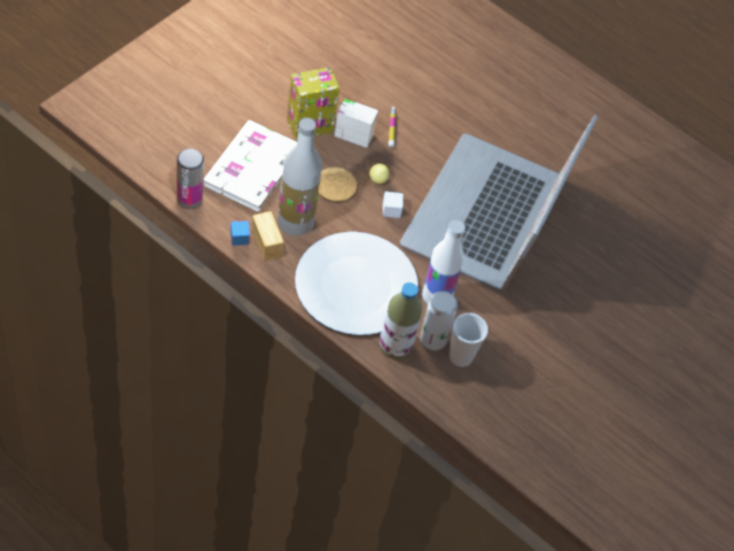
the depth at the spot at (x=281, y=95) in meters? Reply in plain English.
It's about 3.1 metres away.

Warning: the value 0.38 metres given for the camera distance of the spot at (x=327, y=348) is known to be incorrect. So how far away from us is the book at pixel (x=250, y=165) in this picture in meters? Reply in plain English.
Depth: 2.95 metres.

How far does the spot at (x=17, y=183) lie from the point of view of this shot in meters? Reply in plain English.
The depth is 2.41 metres.

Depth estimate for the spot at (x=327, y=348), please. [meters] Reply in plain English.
I'd say 3.75 metres.

